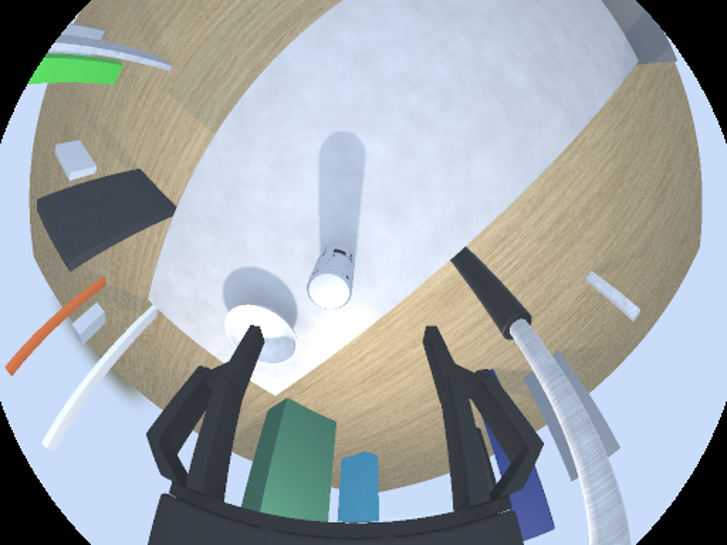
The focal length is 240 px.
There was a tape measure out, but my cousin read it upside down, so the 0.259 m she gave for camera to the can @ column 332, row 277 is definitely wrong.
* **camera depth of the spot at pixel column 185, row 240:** 0.428 m.
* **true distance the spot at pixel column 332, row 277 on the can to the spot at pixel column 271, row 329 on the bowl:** 0.292 m.
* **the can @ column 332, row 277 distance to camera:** 0.327 m.
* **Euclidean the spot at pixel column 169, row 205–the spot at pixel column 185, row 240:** 1.115 m.
